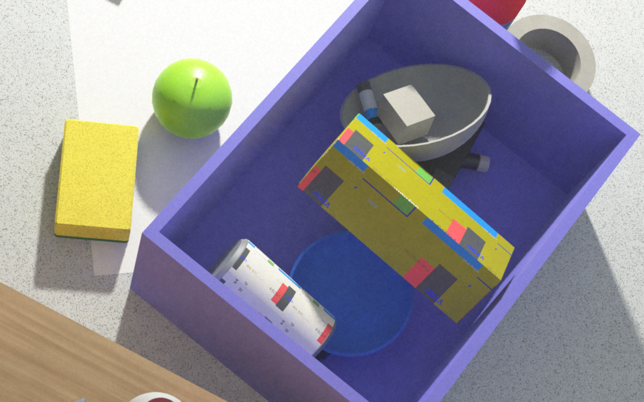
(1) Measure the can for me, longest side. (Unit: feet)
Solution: 0.4 feet
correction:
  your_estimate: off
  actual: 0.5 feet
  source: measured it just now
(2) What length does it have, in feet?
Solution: 0.5 feet
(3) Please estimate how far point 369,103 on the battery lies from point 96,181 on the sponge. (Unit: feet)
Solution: 1.1 feet
